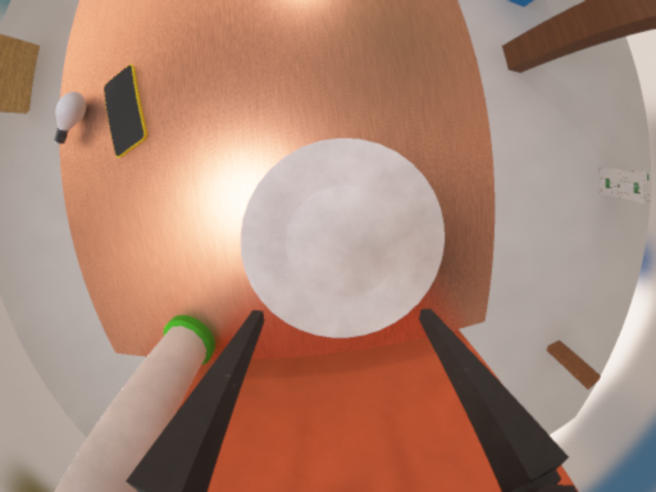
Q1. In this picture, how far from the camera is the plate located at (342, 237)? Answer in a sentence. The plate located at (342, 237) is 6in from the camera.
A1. In camera coordinates, the plate located at (342, 237) has a depth of 6in.

